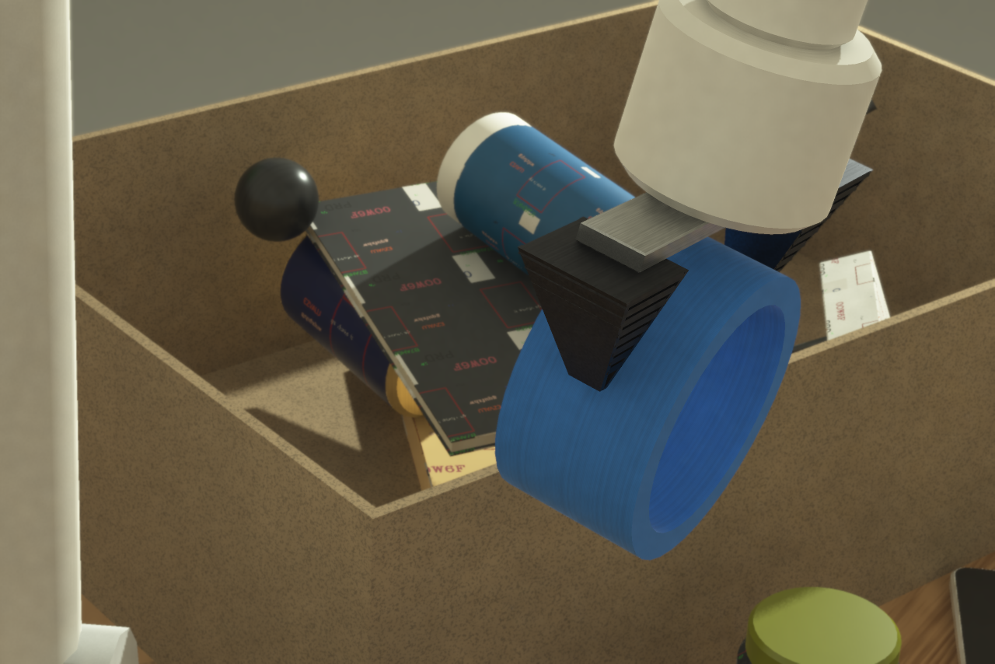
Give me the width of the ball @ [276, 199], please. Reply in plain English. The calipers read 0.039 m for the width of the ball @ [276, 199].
Measured across, the ball @ [276, 199] comes to 0.039 m.

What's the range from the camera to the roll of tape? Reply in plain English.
Relative to the camera, the roll of tape sits at a depth of 0.547 m.

